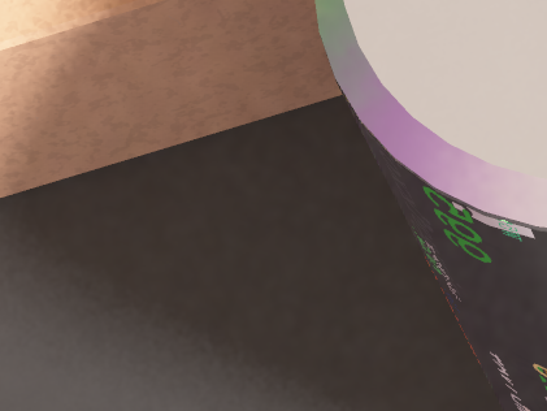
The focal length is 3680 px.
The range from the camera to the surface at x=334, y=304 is 52.5cm.
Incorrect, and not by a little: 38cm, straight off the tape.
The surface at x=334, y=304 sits 38cm from the camera.
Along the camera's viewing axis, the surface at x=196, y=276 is 38.6cm out.
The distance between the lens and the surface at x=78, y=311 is 38.7cm.
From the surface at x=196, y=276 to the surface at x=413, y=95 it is 9.3cm.
